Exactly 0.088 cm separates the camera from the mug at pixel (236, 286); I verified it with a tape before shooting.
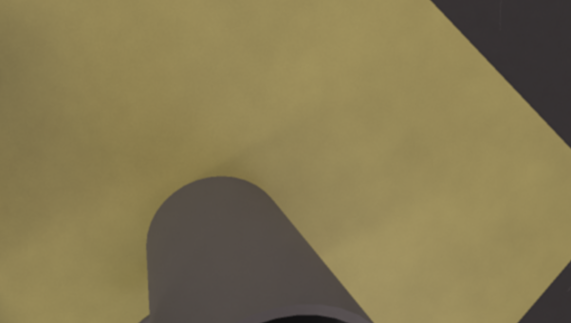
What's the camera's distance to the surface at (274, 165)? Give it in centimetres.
21.4 cm

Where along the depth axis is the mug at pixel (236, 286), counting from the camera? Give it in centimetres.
0.088 cm can't be right. It looks like about 11.9 cm.

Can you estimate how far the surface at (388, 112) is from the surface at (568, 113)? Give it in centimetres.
11 cm

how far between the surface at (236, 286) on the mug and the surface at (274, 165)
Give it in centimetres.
10.1 cm

